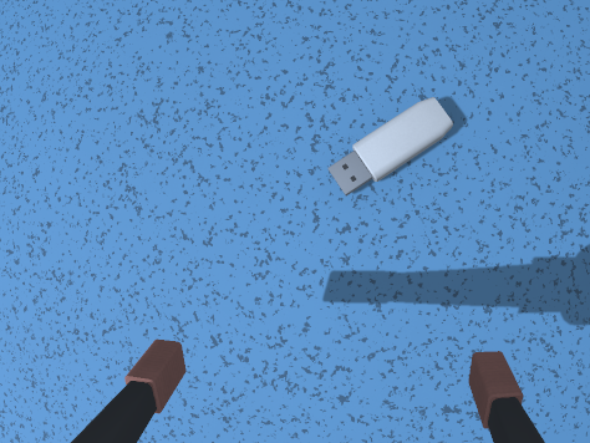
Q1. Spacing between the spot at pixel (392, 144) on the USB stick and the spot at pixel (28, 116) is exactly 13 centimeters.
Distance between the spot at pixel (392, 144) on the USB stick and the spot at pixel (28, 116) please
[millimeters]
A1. 130 millimeters

